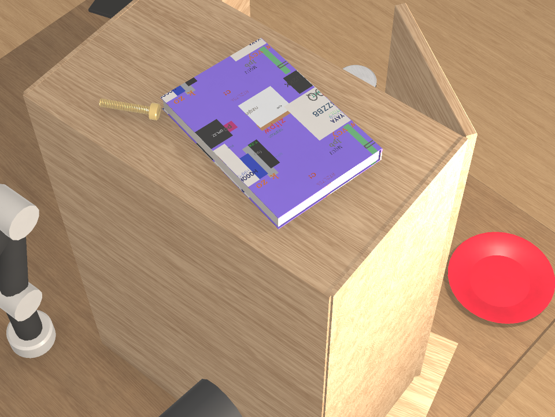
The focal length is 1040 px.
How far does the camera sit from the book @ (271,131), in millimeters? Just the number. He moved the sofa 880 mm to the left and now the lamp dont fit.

1133

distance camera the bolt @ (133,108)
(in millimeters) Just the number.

1165

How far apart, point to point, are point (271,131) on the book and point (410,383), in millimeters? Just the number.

672

